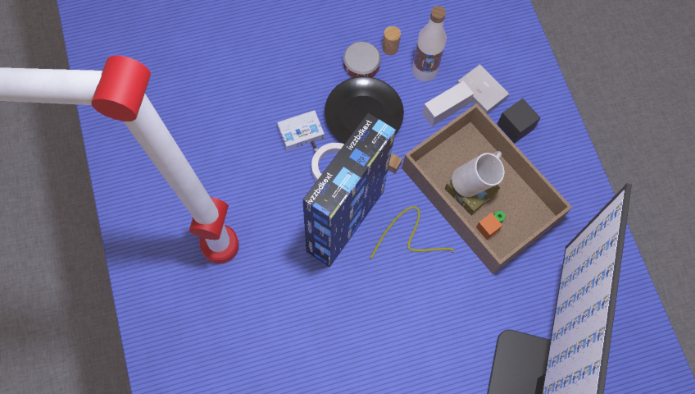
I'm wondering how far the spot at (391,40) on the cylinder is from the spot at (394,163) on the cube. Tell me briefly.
About 0.29 m, straight-line.
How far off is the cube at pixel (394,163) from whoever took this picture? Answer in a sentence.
It's 1.7 m away.
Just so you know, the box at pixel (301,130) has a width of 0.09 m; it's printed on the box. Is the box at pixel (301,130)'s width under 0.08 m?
No.
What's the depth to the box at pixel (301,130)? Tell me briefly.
1.77 m from the camera.
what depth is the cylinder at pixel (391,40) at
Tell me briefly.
1.81 m.
